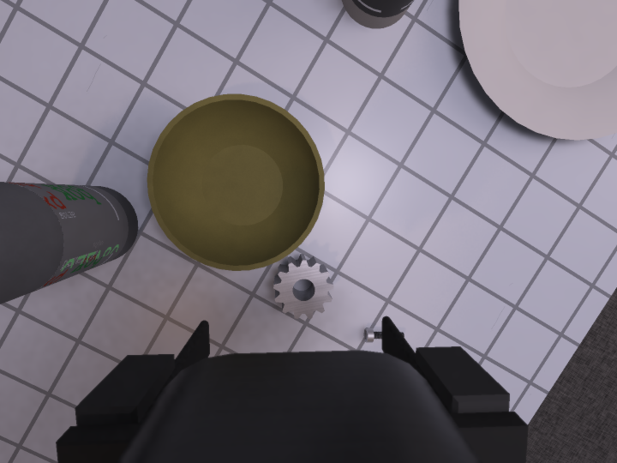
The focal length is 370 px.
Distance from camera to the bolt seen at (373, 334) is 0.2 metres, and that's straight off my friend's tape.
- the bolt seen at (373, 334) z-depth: 0.2 metres
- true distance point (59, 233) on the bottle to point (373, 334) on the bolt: 0.152 metres
